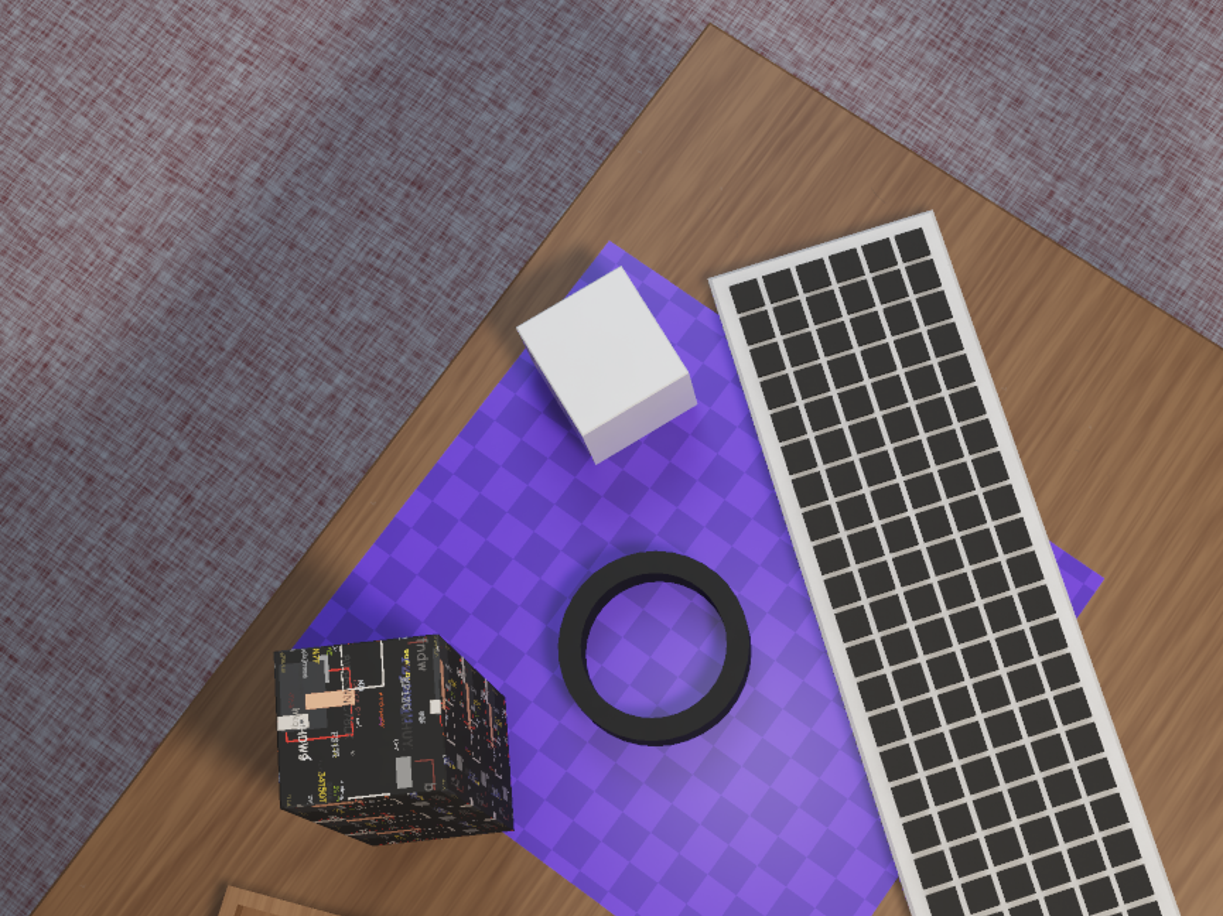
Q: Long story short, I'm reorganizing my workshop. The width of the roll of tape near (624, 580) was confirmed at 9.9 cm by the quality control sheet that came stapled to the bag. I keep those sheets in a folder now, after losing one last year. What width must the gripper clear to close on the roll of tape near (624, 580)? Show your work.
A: Physical size = 9.9 cm (from the question)
There's nothing to calculate: the width is 9.9 cm.
